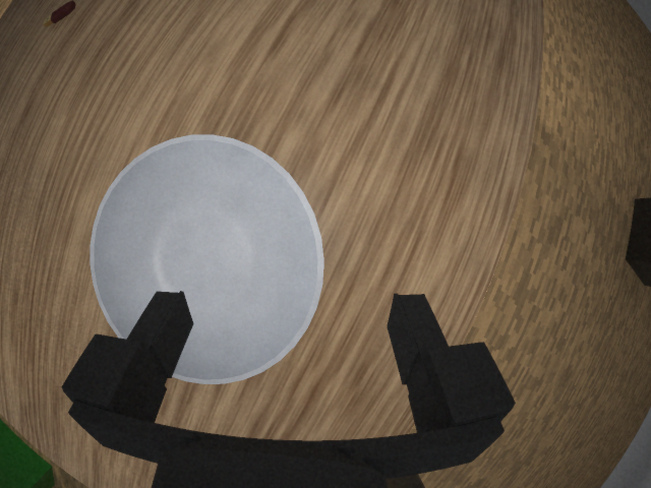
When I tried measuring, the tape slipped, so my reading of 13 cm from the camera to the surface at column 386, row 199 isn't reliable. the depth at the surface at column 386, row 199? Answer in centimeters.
17.5 cm
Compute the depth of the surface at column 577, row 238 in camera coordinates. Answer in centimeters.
112.7 cm
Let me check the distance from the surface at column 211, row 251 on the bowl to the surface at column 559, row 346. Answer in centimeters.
173.7 cm
